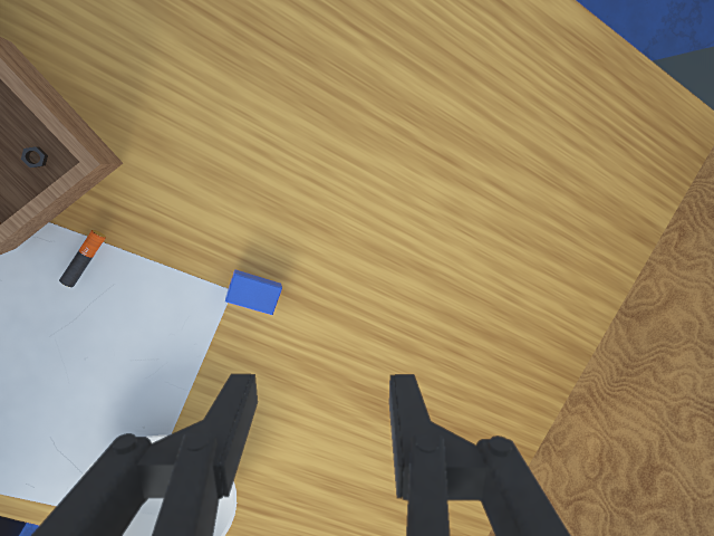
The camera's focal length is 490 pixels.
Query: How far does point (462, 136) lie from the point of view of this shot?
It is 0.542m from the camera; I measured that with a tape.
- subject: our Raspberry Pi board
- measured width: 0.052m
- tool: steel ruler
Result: The camera is separated from point (462, 136) by 0.542m.
